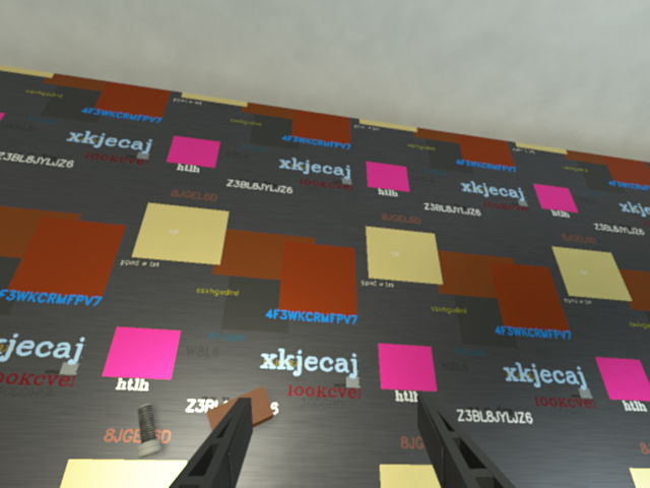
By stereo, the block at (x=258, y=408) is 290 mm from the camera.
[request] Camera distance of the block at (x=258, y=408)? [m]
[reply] 0.29m.
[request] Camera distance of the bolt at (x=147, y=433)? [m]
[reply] ~0.279m.
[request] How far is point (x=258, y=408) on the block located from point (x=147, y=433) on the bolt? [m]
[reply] ~0.08m.
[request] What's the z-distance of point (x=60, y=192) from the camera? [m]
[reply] ~0.381m.
